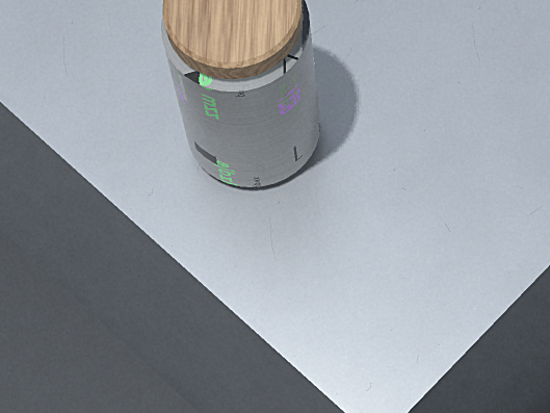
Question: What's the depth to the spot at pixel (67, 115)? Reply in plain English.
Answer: The depth of the spot at pixel (67, 115) is 105.4 centimetres.

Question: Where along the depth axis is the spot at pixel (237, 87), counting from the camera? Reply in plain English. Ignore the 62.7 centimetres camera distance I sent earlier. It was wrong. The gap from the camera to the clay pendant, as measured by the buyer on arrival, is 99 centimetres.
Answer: The depth of the spot at pixel (237, 87) is 92.5 centimetres.

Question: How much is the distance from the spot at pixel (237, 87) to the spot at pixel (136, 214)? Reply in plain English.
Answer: Taking depth into account, the spot at pixel (237, 87) and the spot at pixel (136, 214) are 13.1 centimetres apart.

